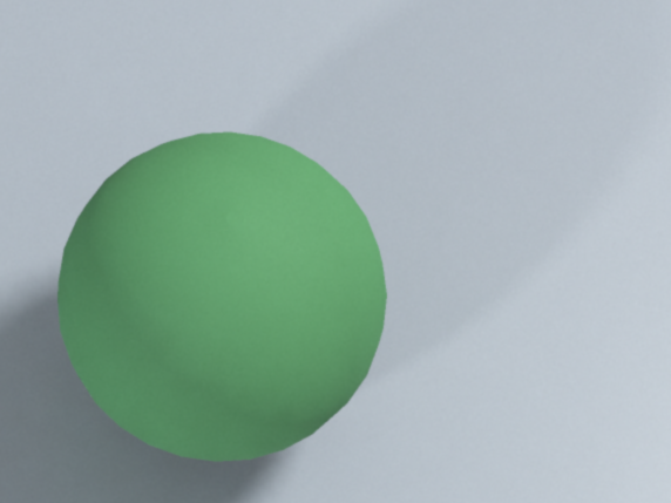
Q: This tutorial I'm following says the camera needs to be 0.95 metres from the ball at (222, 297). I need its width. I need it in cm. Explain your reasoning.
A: Distance from the camera ≈ 50.9 cm
Opposite edges: (60, 273), (383, 319)
Apparent size = √((383 - 60)² + (319 - 273)²) = 326 px
Focal length ≈ 3010 px
True size = distance from the camera × apparent size / focal length = 50.9 × 326 / 3010 = 5.5 cm
